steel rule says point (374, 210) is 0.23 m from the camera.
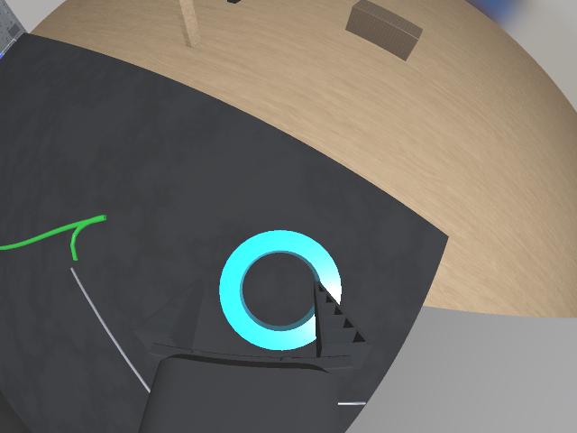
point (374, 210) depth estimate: 0.23 m
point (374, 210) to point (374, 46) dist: 1.393 m
